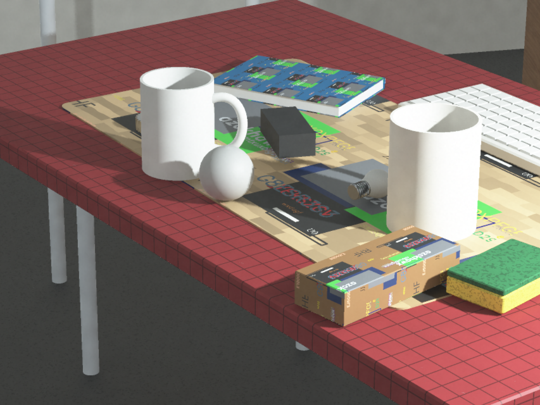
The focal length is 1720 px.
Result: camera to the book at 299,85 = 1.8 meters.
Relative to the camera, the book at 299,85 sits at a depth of 1.8 meters.
